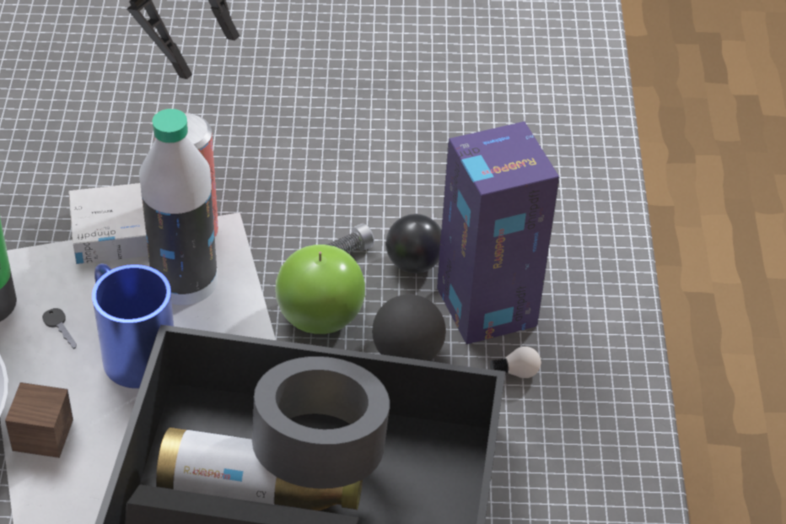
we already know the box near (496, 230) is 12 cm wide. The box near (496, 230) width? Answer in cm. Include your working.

True size = 12.0 cm, as given
So the width is 12.0 cm.
